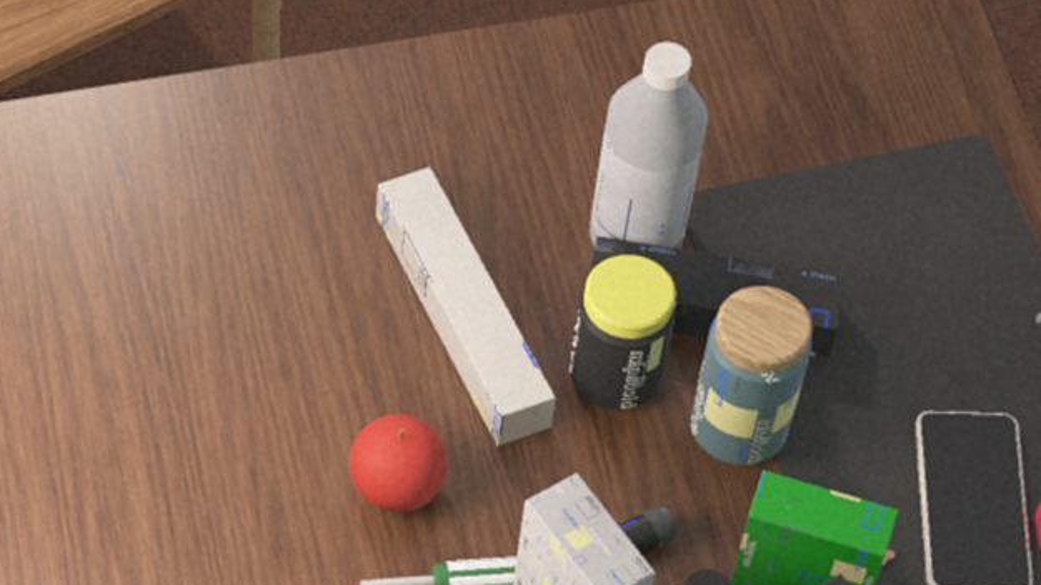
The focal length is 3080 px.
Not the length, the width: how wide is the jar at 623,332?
0.06 m, roughly.
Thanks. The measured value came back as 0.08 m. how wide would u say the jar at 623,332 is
0.08 m wide.
